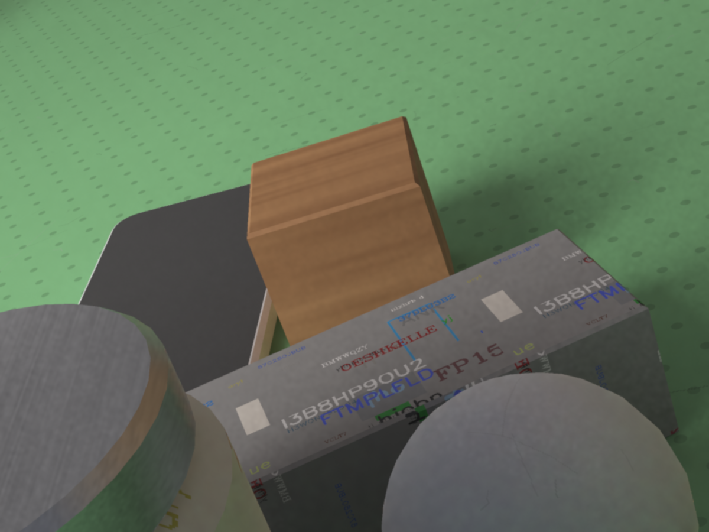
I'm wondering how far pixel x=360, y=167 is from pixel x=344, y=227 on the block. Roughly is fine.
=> 0.02 meters
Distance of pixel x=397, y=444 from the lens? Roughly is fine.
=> 0.28 meters
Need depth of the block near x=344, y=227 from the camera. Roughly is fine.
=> 0.35 meters
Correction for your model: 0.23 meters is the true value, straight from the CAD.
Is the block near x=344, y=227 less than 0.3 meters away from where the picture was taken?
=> yes
